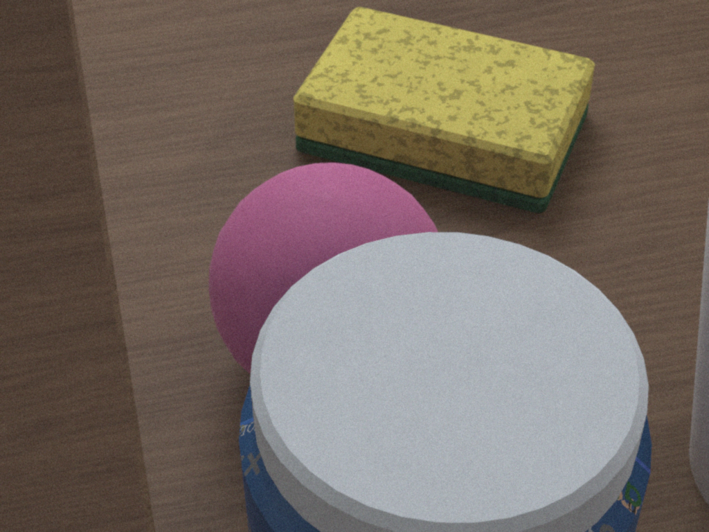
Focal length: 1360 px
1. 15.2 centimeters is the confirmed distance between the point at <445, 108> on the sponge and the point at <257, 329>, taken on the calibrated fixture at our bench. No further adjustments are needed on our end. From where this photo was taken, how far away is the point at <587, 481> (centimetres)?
28.8
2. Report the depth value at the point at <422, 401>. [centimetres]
30.4
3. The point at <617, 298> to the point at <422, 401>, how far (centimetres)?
21.2
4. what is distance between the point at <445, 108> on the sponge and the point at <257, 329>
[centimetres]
15.2
